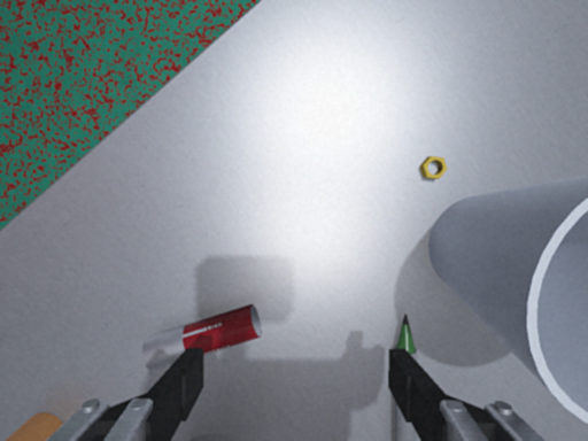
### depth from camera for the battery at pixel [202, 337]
18 cm

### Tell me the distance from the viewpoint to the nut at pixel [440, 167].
18 cm

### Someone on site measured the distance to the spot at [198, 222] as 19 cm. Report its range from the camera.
19 cm

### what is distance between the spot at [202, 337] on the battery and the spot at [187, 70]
16 cm

